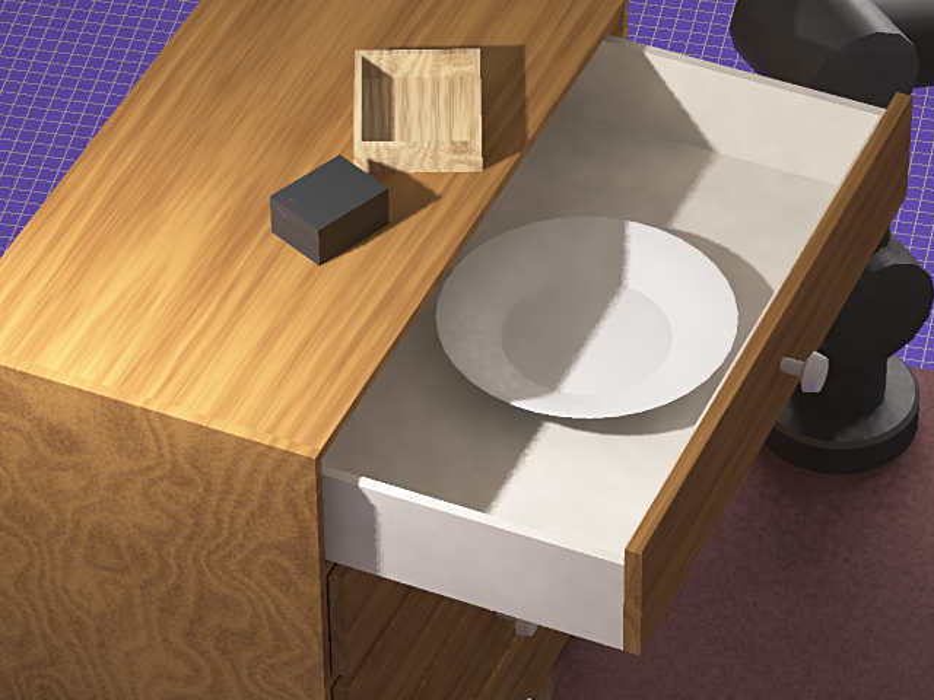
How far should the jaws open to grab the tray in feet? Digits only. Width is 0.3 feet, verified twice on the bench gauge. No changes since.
0.3
